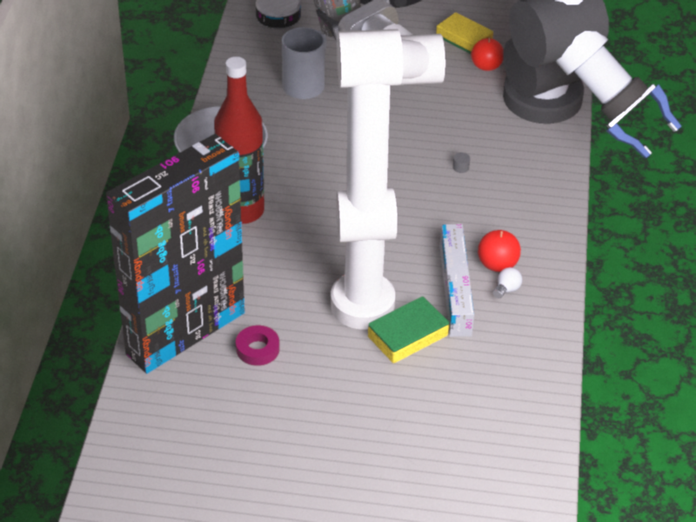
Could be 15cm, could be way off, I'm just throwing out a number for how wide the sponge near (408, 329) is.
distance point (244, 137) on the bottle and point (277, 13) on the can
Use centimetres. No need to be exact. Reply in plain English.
About 55cm.

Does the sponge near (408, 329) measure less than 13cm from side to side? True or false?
True

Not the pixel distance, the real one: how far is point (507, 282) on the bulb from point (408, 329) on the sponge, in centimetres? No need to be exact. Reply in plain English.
Roughly 19cm in a straight line.

